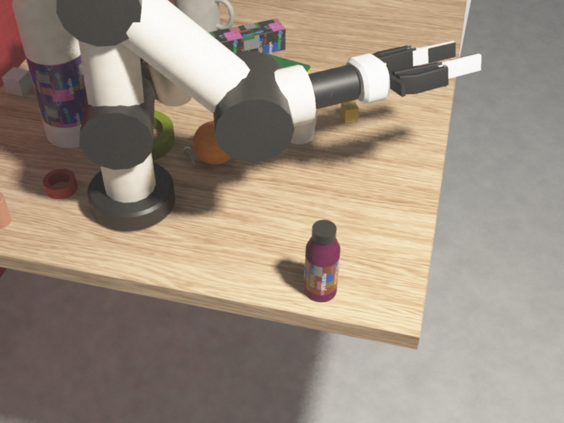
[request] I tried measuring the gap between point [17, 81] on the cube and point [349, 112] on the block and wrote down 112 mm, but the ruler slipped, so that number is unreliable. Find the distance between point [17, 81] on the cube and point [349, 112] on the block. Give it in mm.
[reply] About 559 mm.
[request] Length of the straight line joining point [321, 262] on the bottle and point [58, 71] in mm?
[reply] About 492 mm.
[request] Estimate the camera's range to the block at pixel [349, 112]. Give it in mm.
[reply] About 1249 mm.
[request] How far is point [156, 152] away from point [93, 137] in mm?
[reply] About 219 mm.
